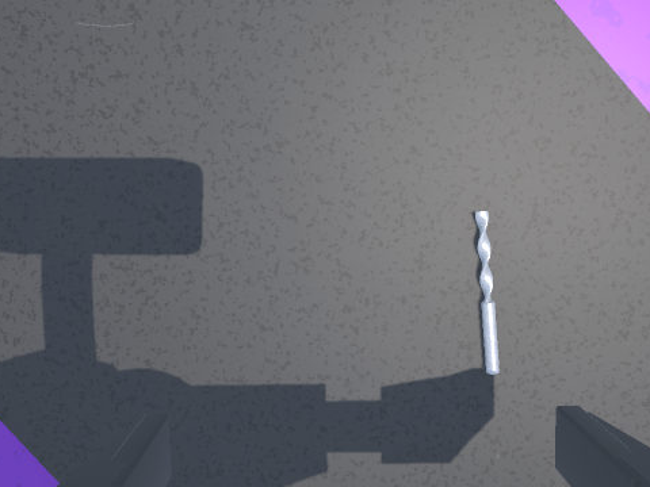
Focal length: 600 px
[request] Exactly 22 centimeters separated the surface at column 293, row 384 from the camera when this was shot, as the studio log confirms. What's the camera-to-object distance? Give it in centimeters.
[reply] 22 centimeters
